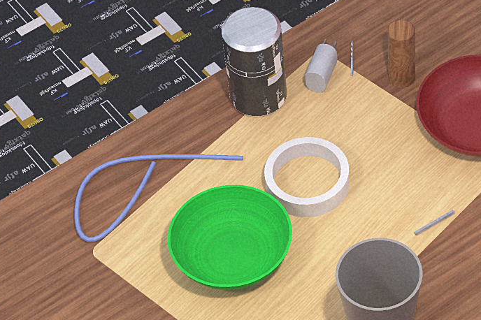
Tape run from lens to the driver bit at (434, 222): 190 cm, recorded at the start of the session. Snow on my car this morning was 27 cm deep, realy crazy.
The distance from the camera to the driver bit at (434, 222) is 190 cm.
